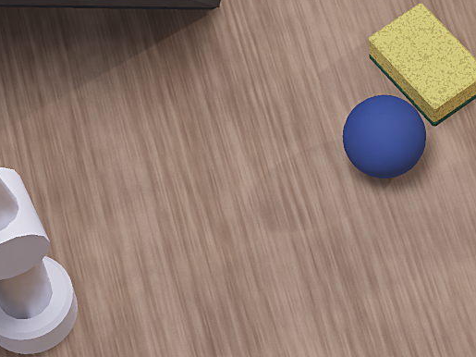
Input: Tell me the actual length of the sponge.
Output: Approximately 9 cm.
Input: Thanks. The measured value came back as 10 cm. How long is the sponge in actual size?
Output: 10 cm.
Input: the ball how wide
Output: Approximately 7 cm.
